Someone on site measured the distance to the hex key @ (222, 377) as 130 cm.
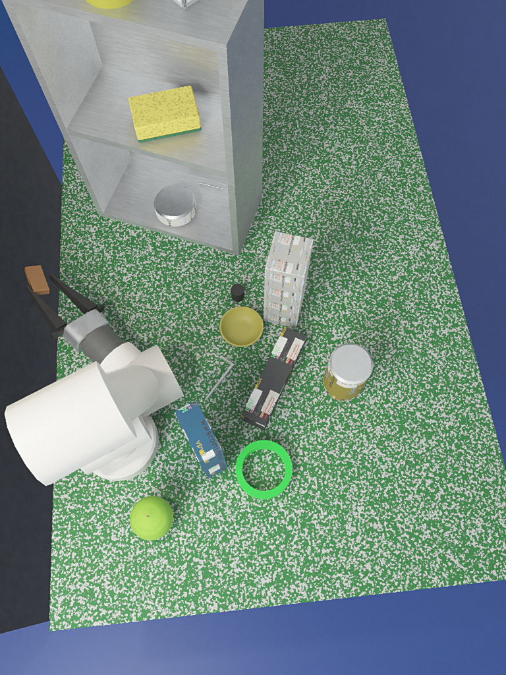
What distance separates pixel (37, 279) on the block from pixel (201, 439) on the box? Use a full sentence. Measured point to point, pixel (37, 279) on the block and pixel (201, 439) on the box are 56.1 cm apart.
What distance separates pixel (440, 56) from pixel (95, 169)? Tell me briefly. Between pixel (440, 56) and pixel (95, 169), the distance is 216.1 cm.
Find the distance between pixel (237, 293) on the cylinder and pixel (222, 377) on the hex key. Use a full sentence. The 3D distance between pixel (237, 293) on the cylinder and pixel (222, 377) on the hex key comes to 20.6 cm.
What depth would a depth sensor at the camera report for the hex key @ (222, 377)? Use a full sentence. Measured from the camera, the hex key @ (222, 377) is 130 cm away.
